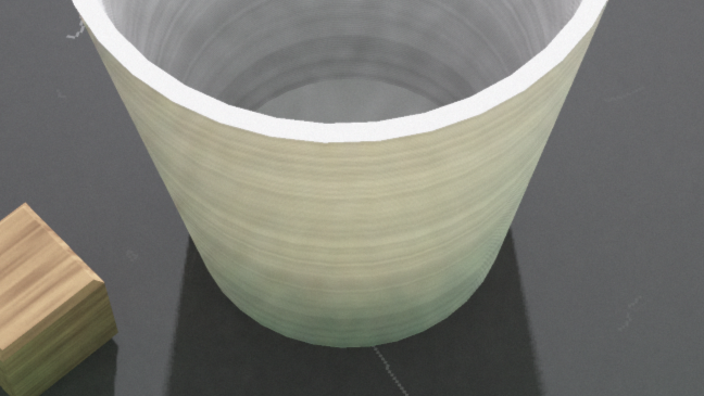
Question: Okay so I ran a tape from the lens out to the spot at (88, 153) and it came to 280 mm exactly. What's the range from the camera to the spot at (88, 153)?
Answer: 280 mm

